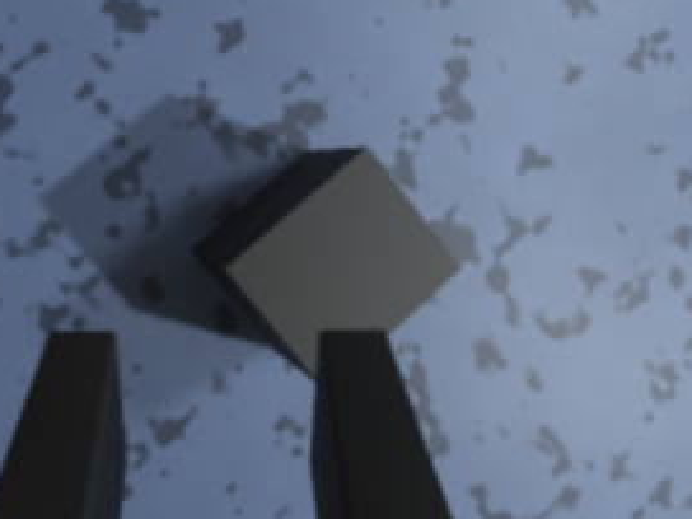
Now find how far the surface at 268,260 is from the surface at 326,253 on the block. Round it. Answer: Somewhere around 1 cm.
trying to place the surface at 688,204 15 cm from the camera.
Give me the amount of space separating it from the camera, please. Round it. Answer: The camera is 25 cm from the surface at 688,204.
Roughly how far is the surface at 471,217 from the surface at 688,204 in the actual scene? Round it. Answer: Close to 6 cm.
